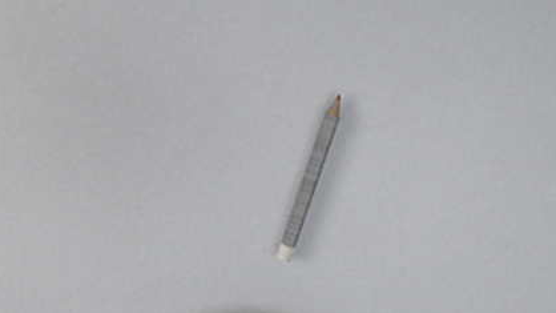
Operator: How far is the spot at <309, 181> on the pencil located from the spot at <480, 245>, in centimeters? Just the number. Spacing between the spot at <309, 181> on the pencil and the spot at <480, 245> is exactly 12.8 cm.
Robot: 12.8
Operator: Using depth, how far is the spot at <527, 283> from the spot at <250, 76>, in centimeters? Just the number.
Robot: 23.7
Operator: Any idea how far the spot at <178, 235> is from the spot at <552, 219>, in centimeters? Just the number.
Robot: 25.3
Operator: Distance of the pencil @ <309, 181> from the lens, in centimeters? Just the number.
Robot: 31.4
